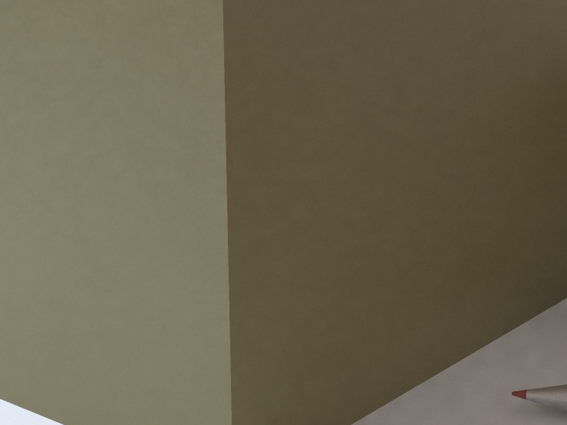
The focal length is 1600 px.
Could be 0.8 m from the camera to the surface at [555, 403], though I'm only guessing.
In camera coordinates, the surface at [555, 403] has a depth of 0.719 m.
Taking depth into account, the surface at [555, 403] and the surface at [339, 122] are 0.167 m apart.
